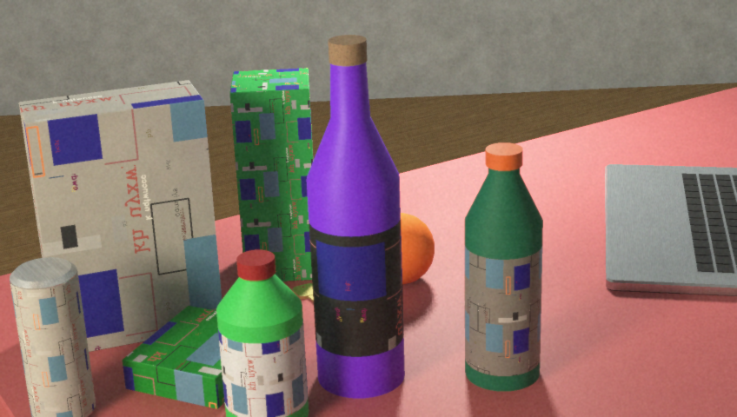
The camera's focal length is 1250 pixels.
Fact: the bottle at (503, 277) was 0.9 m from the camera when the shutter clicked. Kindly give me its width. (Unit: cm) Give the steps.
Distance from the camera = 90.0 cm (from the question)
Edges: (464, 267), (541, 267)
Span in the image = 541 - 464 = 77 px
Actual span = distance from the camera × span in the image / focal length = 90.0 × 77 / 1250 = 5.5 cm
